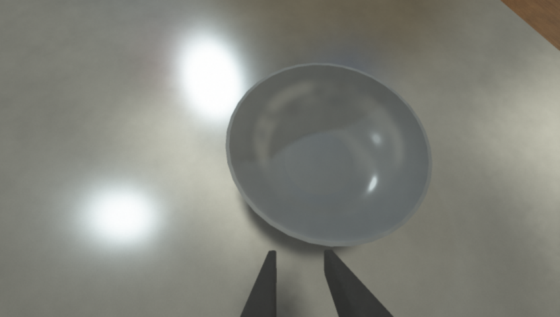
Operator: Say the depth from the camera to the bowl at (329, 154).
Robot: 10.4 inches
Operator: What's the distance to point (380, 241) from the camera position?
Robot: 9.2 inches
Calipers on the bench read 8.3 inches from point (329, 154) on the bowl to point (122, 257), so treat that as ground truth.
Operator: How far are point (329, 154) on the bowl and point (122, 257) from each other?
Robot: 8.3 inches
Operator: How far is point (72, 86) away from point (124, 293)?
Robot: 9.4 inches
